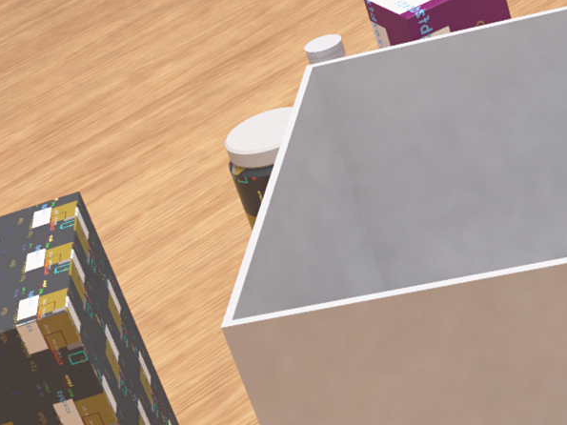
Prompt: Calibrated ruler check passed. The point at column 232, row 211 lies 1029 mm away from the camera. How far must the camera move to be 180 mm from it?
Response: 849 mm

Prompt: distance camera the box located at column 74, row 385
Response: approximately 614 mm

